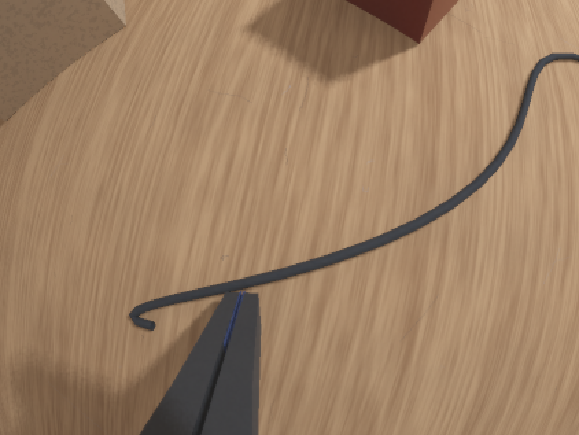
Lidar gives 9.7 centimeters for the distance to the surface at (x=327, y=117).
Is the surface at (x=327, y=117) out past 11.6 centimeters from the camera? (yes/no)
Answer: no
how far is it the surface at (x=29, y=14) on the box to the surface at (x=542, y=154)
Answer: I get 22.6 centimeters.
